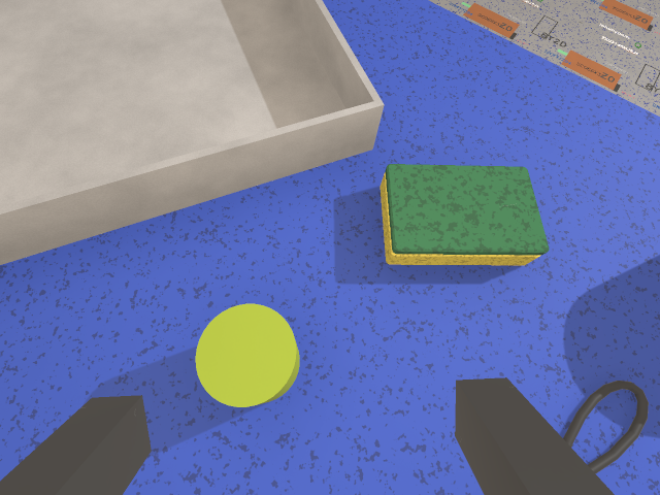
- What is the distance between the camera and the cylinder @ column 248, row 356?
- 142 mm
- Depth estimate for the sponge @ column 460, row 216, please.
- 199 mm
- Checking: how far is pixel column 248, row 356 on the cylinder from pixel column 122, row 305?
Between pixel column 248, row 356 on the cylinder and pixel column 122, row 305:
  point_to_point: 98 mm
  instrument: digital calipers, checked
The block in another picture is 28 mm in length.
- 98 mm
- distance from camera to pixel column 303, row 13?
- 268 mm
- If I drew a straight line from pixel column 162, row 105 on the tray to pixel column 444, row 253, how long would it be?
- 215 mm
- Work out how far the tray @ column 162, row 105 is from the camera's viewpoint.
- 245 mm
